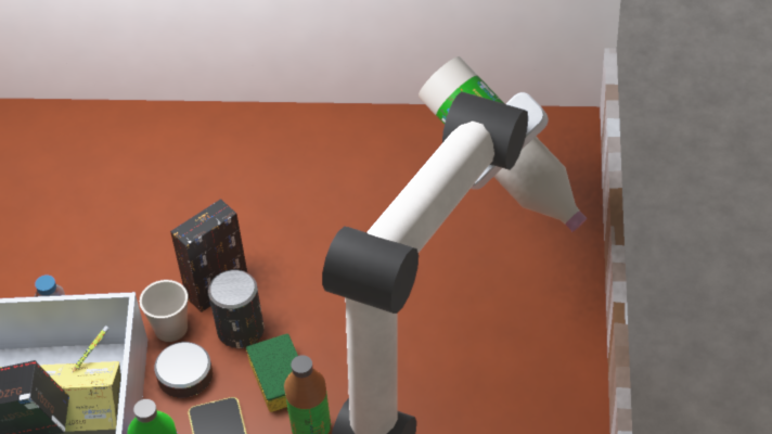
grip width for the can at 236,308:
0.07 m
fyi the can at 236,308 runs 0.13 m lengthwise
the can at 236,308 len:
0.13 m
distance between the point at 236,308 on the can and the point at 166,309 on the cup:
0.18 m
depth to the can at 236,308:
2.57 m
